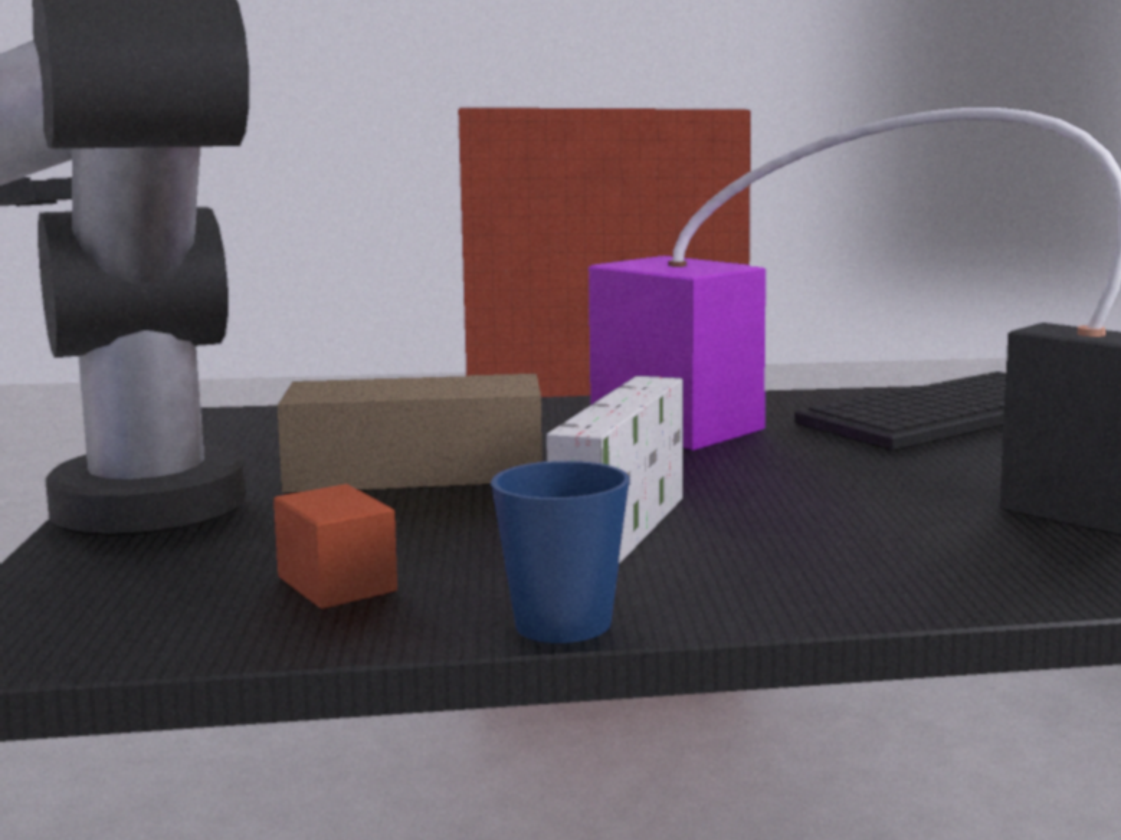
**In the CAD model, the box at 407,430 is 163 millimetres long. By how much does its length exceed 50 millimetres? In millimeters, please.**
113 millimetres

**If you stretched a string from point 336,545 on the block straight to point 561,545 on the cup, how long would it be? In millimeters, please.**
roughly 129 millimetres

